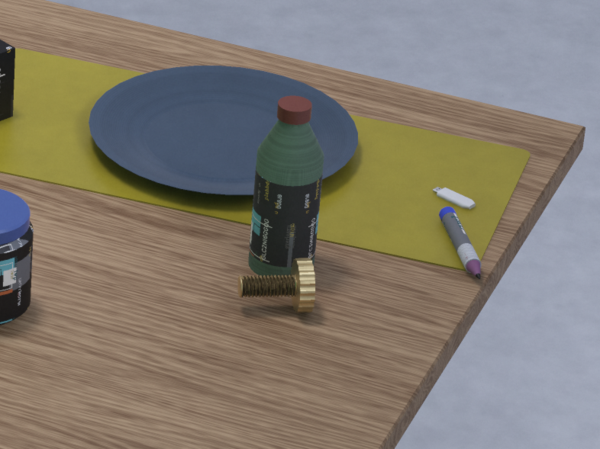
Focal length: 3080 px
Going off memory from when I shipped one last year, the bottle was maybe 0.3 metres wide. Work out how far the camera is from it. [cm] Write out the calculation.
Physical size ~ 5.9 cm
Edges: (254, 184), (321, 189)
Size in the image = sqrt((321 - 254)**2 + (189 - 184)**2) = 67 px
Depth = focal length * physical size / size in the image = 3080 * 5.9 / 67 = 271.2 cm
